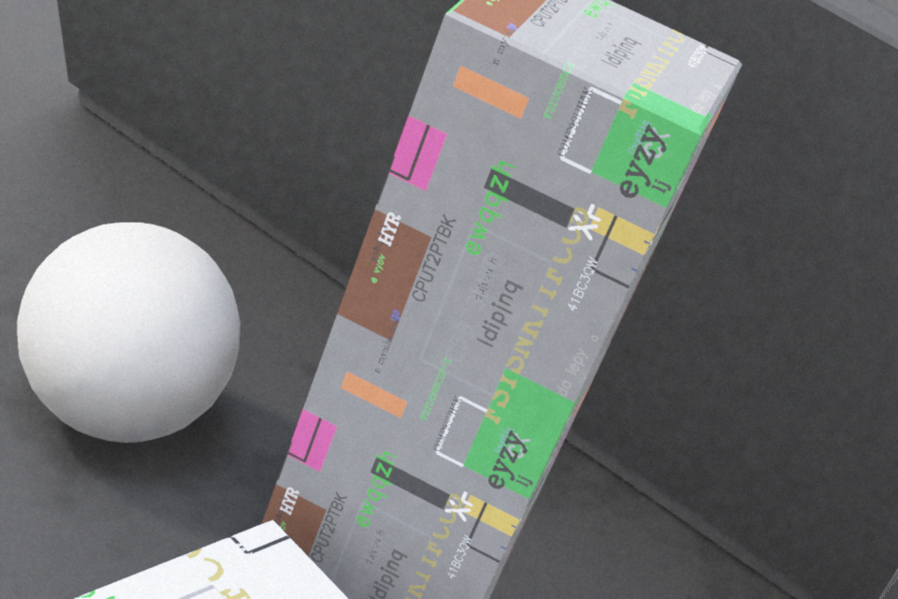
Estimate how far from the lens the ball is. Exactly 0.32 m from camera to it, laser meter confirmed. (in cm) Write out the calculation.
Distance ≈ 32.0 cm, as given
There's nothing to calculate: the depth is 32.0 cm.
